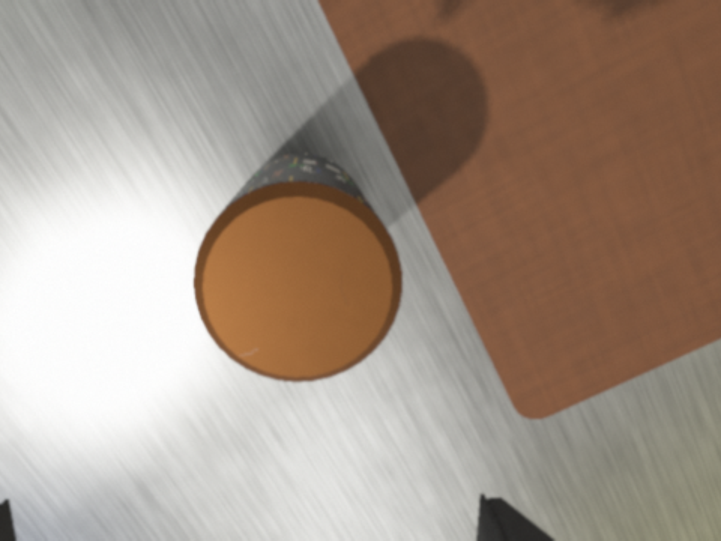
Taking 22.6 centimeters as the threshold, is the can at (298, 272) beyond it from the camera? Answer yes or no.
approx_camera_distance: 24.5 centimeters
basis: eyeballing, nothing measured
no
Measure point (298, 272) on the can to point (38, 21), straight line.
19.4 centimeters
